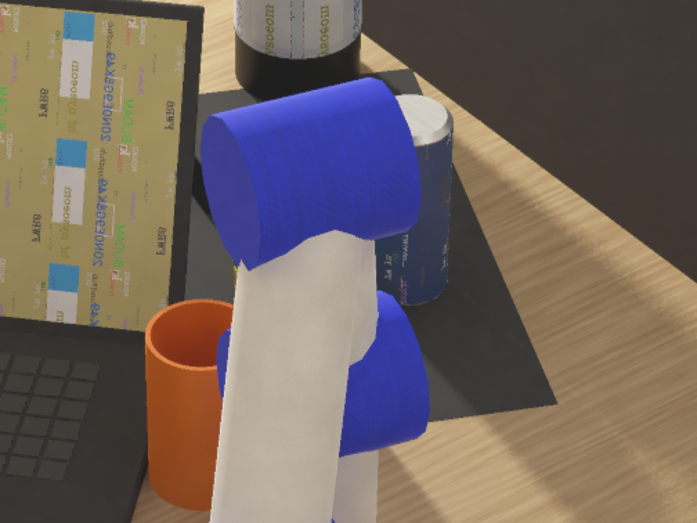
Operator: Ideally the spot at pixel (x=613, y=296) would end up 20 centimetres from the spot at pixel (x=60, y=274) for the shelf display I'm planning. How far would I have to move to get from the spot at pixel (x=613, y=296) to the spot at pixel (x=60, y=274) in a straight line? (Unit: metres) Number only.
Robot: 0.36
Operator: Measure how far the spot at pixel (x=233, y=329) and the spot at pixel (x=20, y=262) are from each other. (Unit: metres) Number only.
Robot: 0.38
